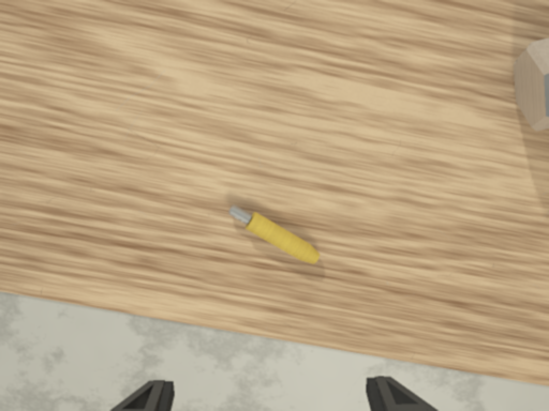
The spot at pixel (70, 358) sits 0.28 m from the camera.
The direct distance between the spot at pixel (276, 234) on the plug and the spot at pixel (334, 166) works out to 0.041 m.
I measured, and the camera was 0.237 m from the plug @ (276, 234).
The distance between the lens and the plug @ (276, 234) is 0.237 m.
